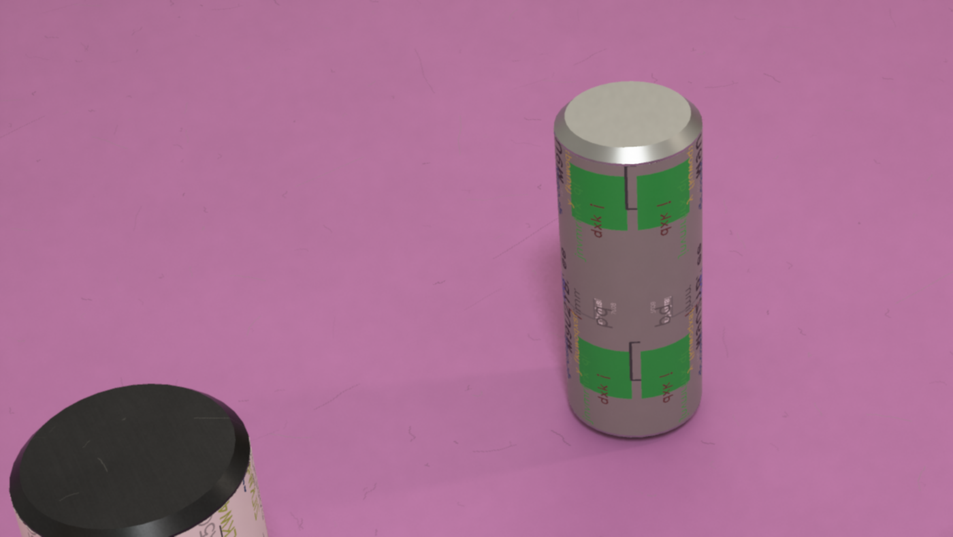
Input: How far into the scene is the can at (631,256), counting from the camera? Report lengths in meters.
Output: 0.66 m.
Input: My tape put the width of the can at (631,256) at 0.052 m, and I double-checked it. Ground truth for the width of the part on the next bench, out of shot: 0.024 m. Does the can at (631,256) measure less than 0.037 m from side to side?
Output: Nope.
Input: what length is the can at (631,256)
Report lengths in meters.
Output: 0.14 m.
